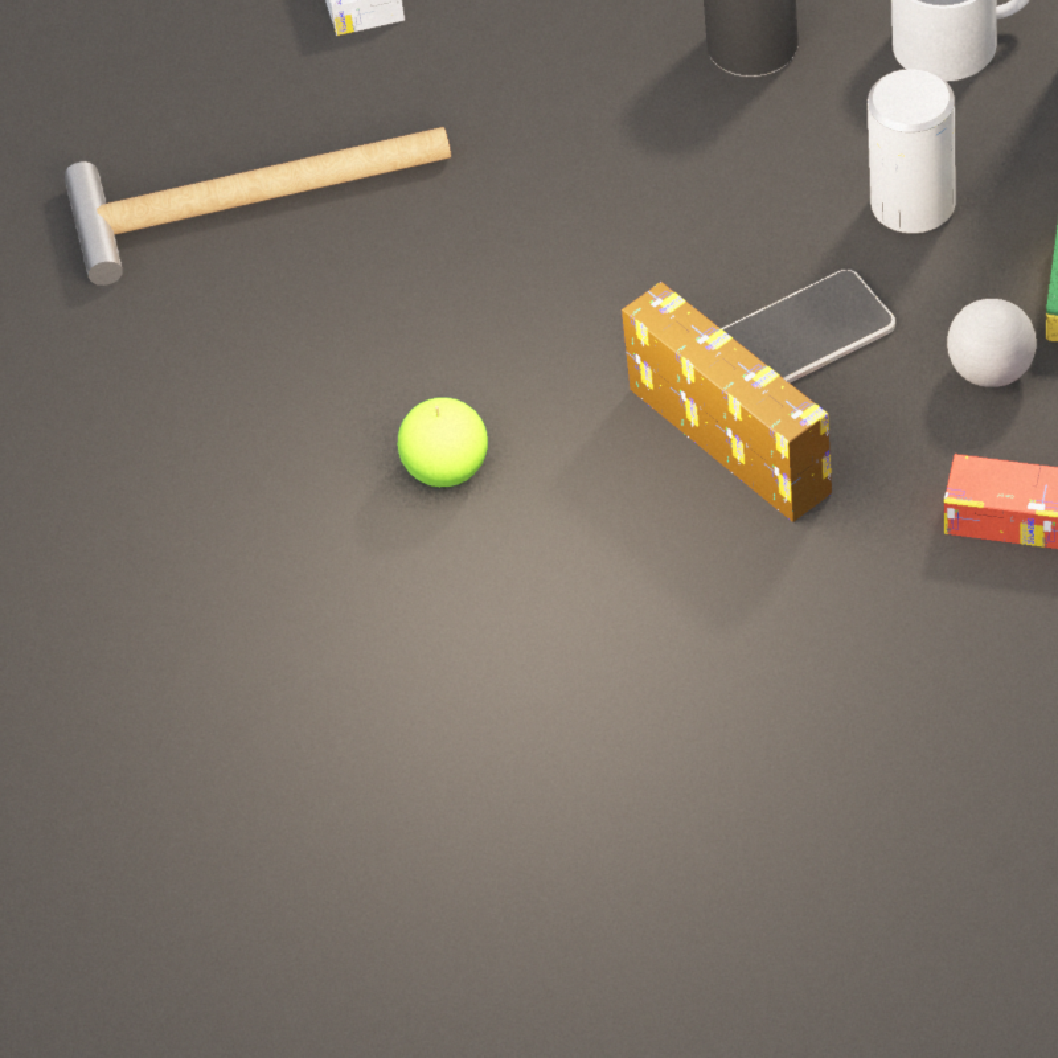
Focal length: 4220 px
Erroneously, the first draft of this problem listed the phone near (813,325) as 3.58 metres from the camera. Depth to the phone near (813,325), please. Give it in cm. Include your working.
Real size ≈ 10.6 cm
Endpoints: (755, 355), (875, 296)
Size in pixels = √((875 − 755)² + (355 − 296)²) = 134 px
Depth = focal length × real size / size in pixels = 4220 × 10.6 / 134 = 333.8 cm
